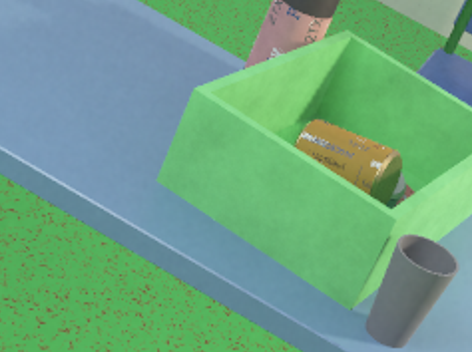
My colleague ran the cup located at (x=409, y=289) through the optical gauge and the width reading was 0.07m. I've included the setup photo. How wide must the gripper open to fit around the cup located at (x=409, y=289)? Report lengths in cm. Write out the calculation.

Real span: about 7.0 cm (given)
There's nothing to calculate: the width is 7.0 cm.
